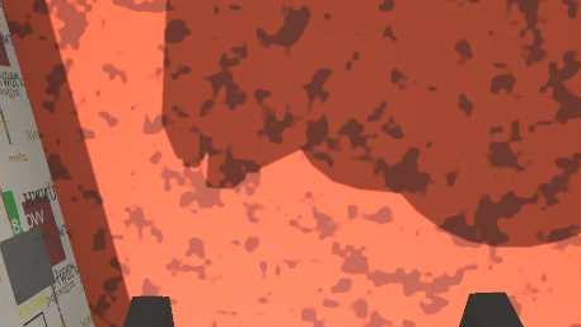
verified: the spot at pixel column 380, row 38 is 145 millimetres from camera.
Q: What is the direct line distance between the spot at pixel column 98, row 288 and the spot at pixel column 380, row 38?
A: around 110 millimetres
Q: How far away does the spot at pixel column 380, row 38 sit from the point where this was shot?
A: 145 millimetres
